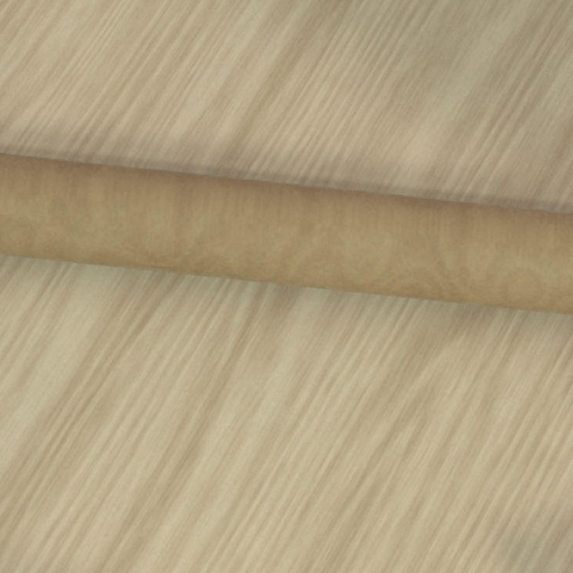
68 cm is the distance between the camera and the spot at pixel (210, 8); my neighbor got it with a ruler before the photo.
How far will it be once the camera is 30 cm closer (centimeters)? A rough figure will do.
38 cm
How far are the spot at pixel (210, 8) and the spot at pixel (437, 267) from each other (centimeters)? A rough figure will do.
approximately 11 cm
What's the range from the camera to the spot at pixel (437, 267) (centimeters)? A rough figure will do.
approximately 62 cm
